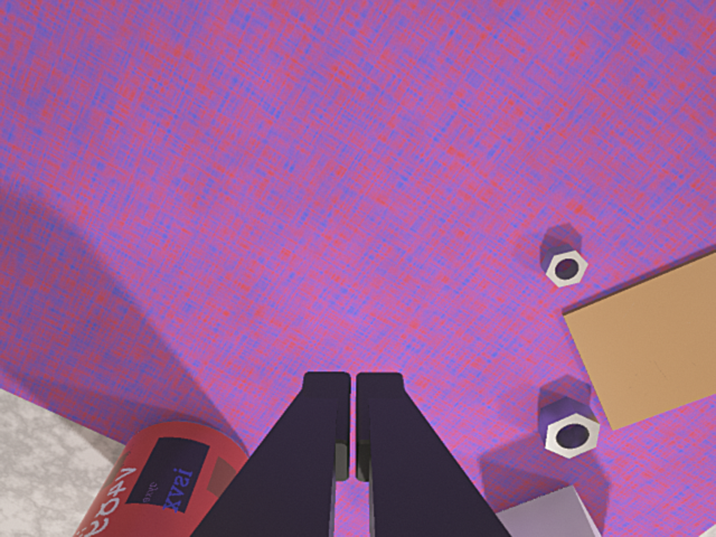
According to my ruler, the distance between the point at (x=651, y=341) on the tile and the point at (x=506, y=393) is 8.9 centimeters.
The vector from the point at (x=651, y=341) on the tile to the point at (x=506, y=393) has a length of 8.9 centimeters.
